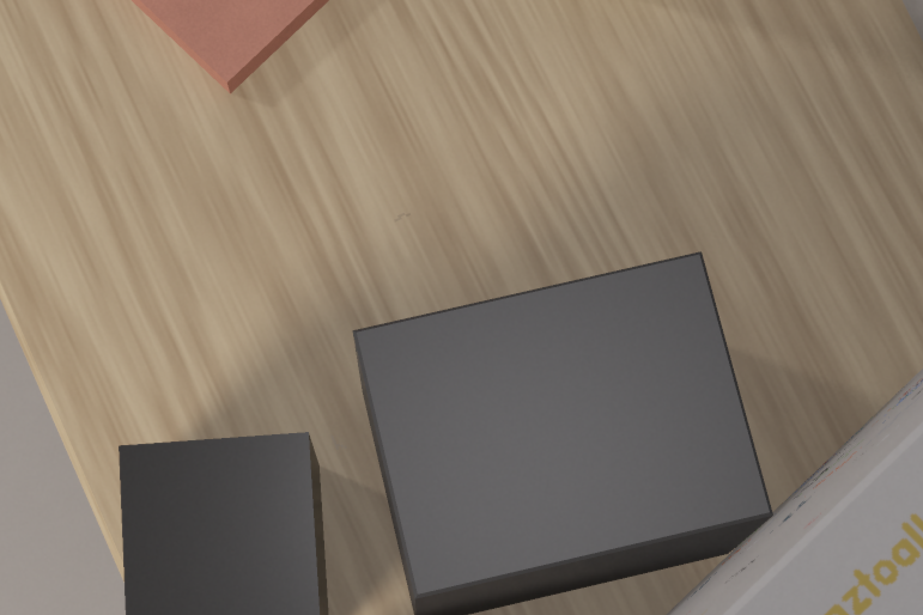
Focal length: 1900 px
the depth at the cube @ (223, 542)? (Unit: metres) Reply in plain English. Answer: About 0.449 m from the camera.
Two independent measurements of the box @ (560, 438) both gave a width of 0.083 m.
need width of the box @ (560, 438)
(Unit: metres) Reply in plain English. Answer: 0.083 m
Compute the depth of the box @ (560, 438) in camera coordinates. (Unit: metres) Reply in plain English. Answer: The depth is 0.428 m.
